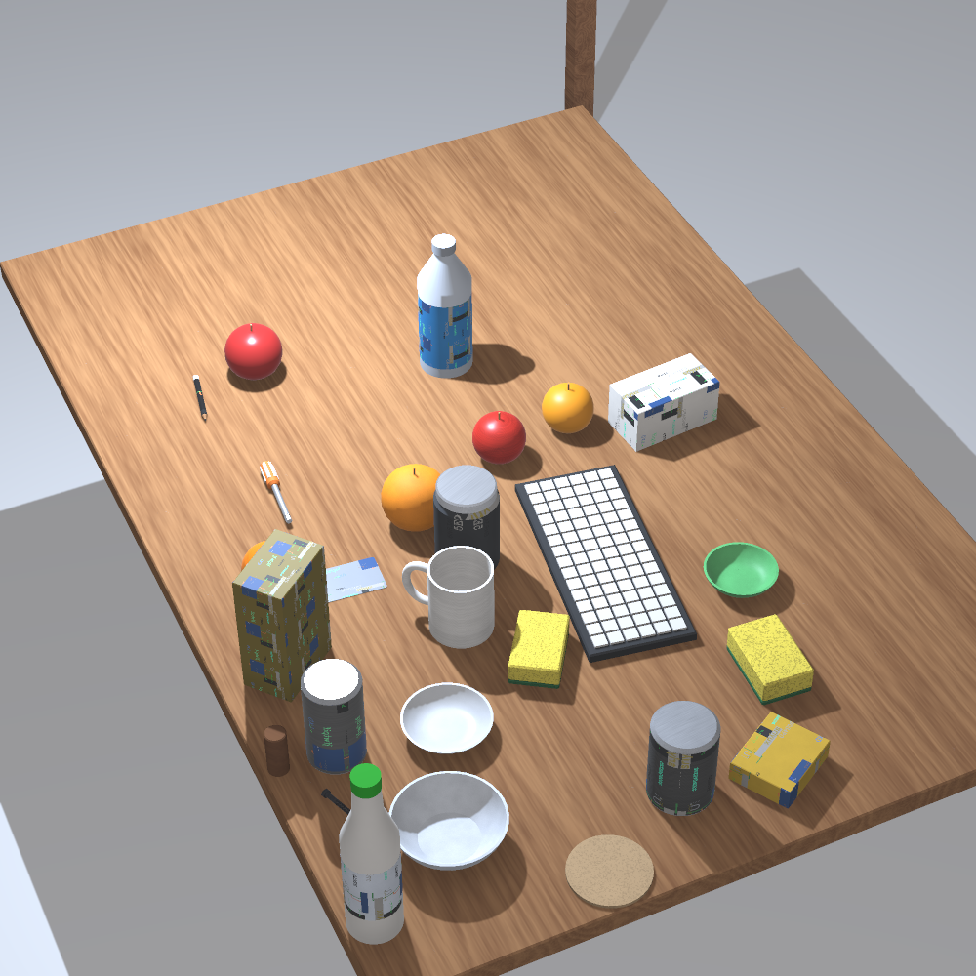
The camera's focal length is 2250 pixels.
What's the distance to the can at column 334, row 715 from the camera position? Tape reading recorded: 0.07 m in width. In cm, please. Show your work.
Real size = 7.0 cm, as given
Edge pixels: (303, 718), (364, 714)
Size in the image = √((364 - 303)² + (718 - 714)²) = 61 px
Distance from the camera = focal length × real size / size in the image = 2250 × 7.0 / 61 = 258.2 cm
